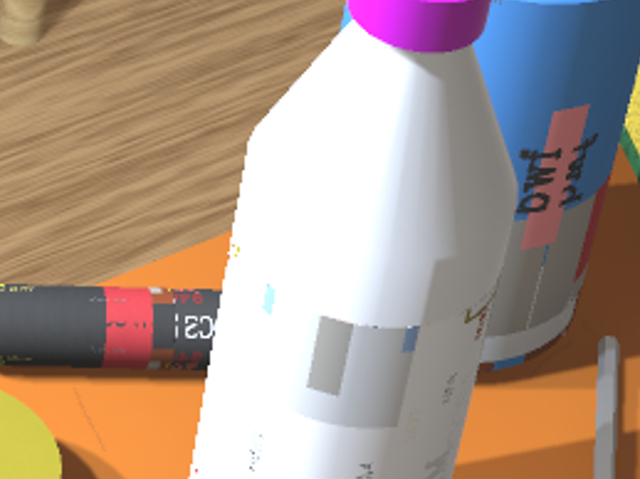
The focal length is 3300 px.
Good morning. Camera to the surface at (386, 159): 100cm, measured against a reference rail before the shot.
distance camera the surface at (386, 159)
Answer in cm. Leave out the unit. 100
